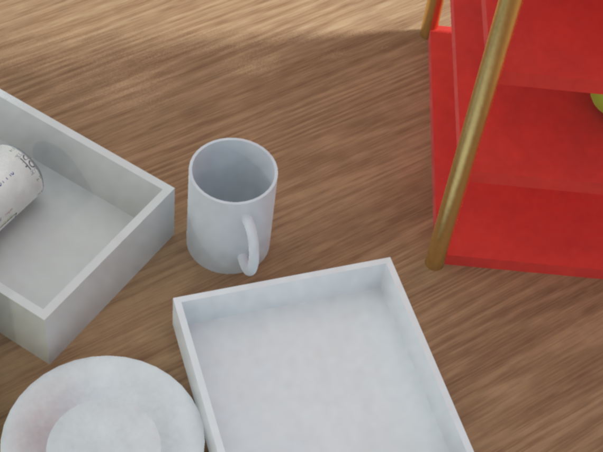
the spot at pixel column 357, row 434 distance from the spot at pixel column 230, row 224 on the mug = 238 mm.
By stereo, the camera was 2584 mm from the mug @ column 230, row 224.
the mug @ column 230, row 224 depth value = 2584 mm.
